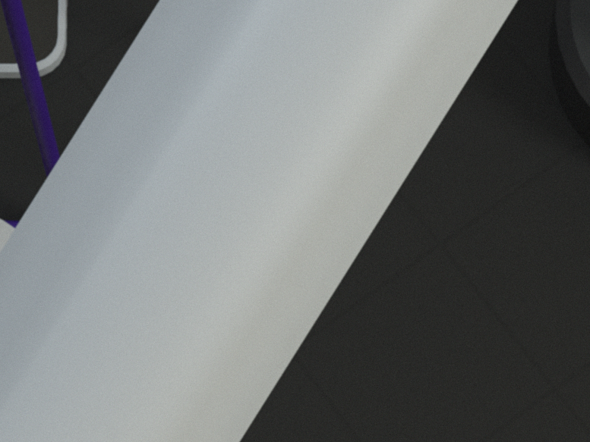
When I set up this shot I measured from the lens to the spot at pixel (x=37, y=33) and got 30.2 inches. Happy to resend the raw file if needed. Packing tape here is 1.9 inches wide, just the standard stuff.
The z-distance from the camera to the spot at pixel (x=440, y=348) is 29.4 inches.
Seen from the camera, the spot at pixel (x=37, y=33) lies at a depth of 30.2 inches.
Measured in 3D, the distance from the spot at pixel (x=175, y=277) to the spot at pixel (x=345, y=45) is 1.7 inches.
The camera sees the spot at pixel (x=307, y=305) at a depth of 17.9 inches.
